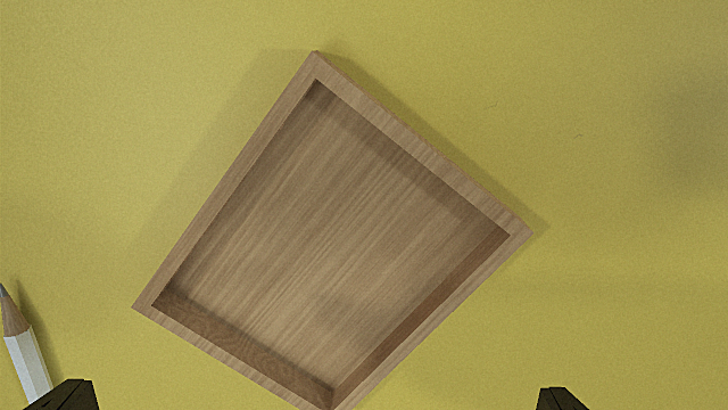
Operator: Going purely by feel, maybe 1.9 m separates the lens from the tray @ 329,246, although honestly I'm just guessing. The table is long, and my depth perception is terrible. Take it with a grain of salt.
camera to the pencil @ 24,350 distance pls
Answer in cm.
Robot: In camera coordinates, the pencil @ 24,350 has a depth of 17.8cm.
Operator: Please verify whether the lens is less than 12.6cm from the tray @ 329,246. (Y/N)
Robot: N
